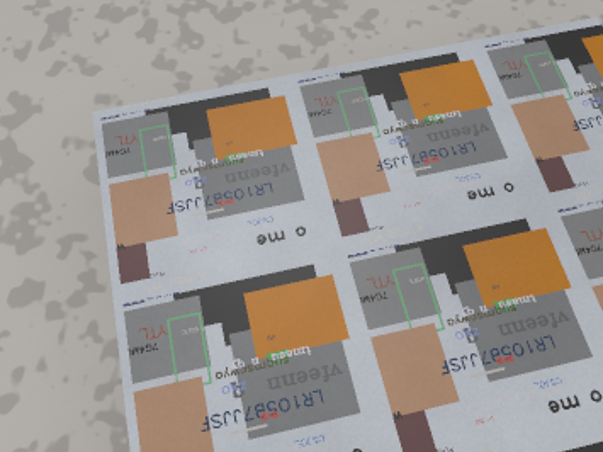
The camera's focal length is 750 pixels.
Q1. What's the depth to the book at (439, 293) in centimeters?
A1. 19.9

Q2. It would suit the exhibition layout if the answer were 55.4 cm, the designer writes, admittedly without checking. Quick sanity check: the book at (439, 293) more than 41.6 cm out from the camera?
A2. nope

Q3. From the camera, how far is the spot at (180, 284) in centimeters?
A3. 20.1

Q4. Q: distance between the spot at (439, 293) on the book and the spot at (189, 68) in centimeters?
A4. 12.8

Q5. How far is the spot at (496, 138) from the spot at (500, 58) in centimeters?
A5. 3.1

